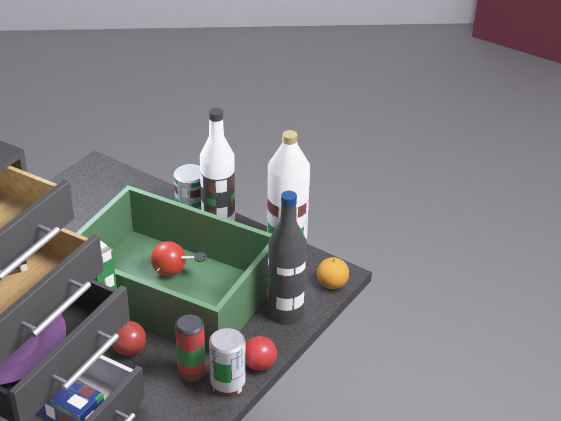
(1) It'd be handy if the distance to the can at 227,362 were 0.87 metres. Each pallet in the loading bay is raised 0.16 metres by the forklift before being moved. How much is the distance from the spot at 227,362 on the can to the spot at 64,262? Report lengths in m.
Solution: 0.38
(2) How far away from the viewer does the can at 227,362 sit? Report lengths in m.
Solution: 1.85
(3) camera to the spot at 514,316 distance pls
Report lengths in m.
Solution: 3.34
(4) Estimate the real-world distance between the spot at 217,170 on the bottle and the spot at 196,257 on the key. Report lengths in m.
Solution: 0.2
